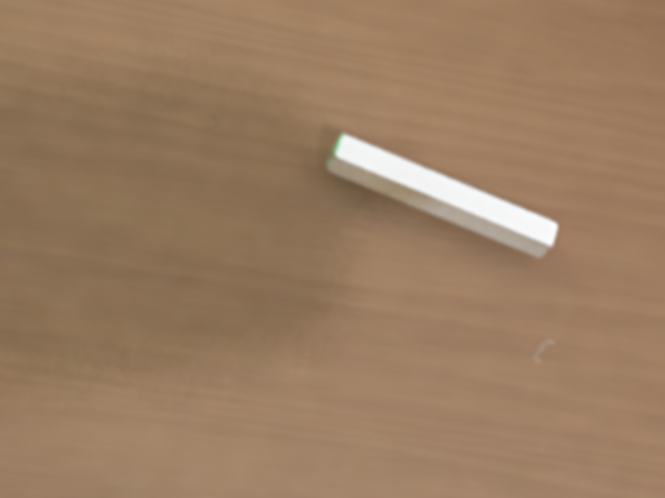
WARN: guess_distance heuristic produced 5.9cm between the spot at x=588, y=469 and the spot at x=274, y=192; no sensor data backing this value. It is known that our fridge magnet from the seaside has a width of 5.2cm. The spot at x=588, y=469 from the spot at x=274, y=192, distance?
approx. 8.1cm

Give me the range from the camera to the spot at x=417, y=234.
approx. 20cm

